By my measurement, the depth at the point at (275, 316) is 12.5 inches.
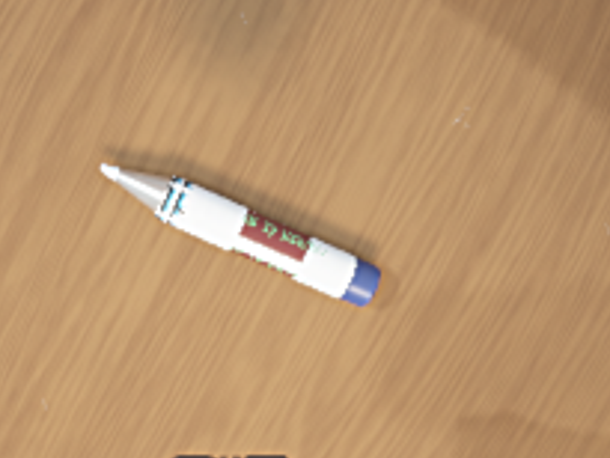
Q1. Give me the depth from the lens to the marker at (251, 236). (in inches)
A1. 11.4 inches.

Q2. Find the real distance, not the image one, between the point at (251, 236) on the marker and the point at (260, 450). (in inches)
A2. 4.6 inches.

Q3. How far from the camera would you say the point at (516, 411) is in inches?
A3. 13.4 inches.

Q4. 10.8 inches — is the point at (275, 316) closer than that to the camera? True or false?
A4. False.

